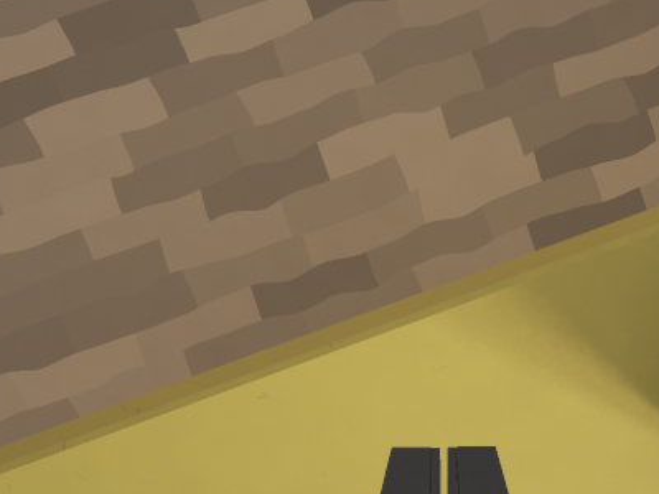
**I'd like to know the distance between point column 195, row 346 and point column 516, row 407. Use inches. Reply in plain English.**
The segment joining point column 195, row 346 and point column 516, row 407 has a length of 26.4 inches.

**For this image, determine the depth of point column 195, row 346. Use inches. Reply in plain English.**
The z-distance from the camera to point column 195, row 346 is 34.9 inches.

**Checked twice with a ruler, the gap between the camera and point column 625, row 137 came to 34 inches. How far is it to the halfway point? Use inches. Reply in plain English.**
That would be 17 inches.

